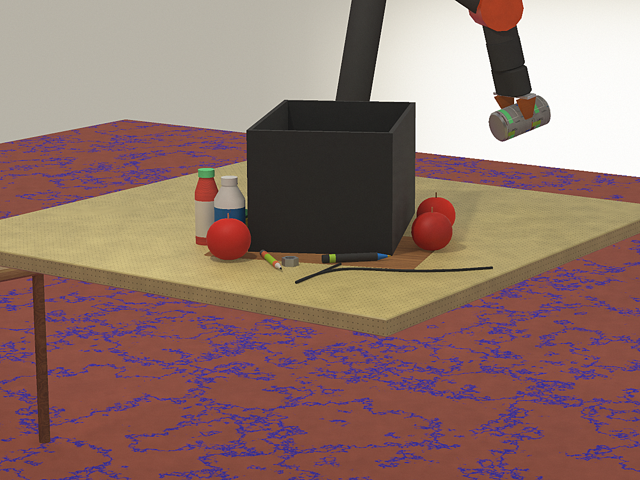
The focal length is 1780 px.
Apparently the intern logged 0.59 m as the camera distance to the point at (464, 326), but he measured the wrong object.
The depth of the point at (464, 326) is 5.46 m.
